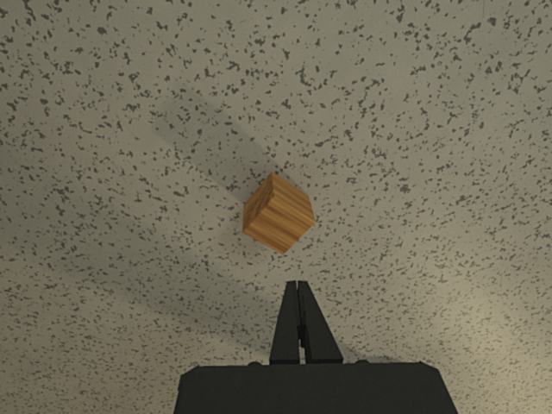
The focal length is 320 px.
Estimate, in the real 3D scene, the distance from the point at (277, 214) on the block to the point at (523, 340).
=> 12.9 inches
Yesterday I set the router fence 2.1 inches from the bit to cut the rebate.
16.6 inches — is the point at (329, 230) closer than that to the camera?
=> Yes
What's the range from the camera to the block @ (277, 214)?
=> 7.5 inches
